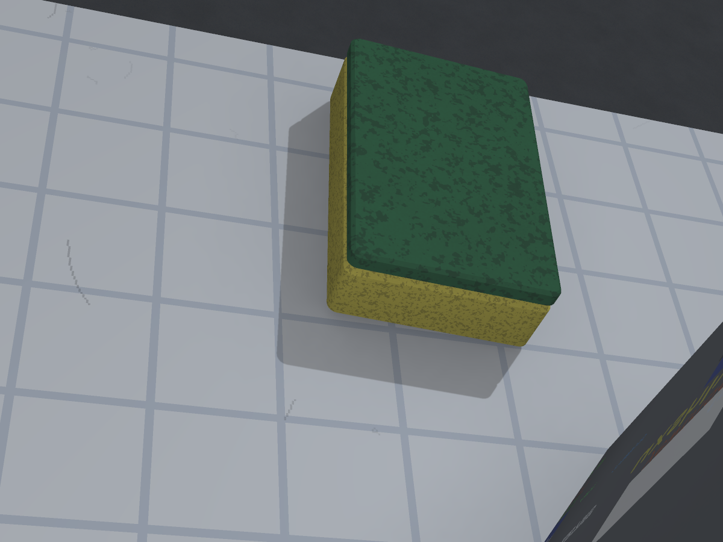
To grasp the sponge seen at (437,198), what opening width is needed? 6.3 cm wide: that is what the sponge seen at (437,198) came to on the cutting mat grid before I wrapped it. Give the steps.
Physical size ~ 6.3 cm (your figure)
So the width is 6.3 cm.
